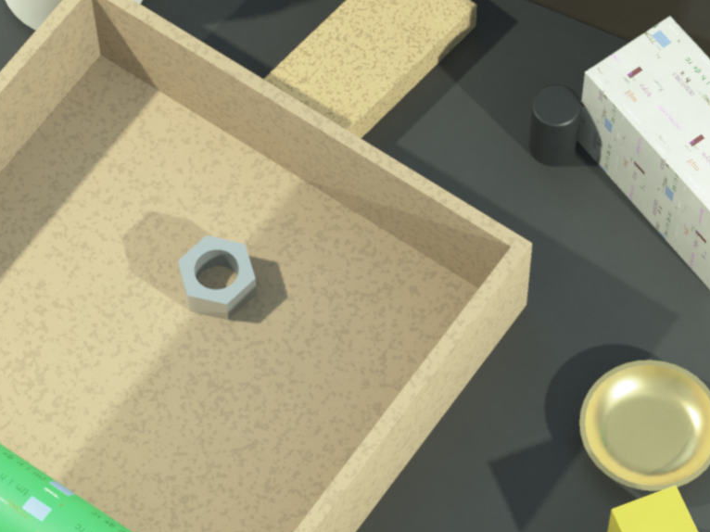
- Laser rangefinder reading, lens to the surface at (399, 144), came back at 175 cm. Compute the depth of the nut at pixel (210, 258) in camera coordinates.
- Roughly 170 cm
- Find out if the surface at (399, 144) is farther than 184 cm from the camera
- No
